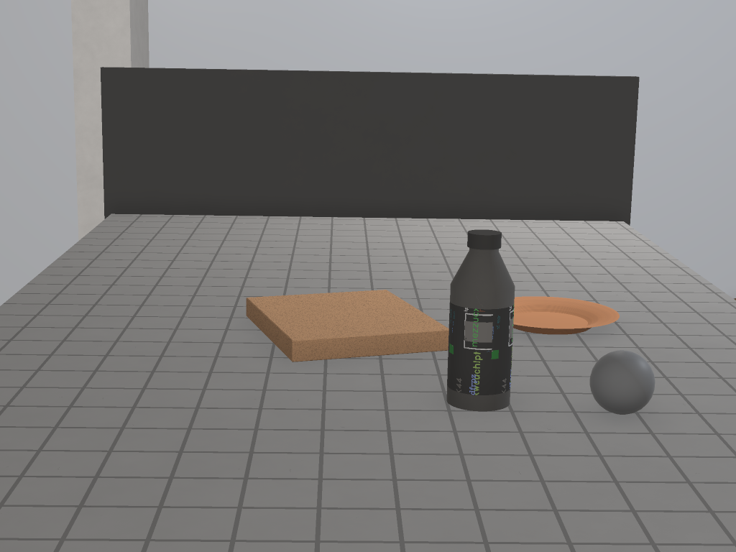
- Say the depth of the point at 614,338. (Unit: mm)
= 1334
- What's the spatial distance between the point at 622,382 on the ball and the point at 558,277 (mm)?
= 622
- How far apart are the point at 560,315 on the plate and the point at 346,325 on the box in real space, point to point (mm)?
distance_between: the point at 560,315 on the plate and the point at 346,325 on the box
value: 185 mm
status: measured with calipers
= 185
